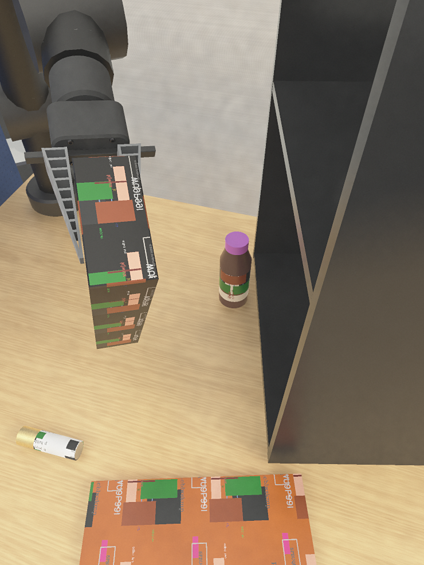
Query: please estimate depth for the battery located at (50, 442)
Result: 45.9 centimeters
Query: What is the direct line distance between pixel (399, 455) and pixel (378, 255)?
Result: 31.4 centimeters
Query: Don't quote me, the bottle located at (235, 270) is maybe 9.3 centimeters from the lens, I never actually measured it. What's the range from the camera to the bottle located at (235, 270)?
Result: 54.8 centimeters
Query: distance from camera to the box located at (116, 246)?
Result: 24.4 centimeters
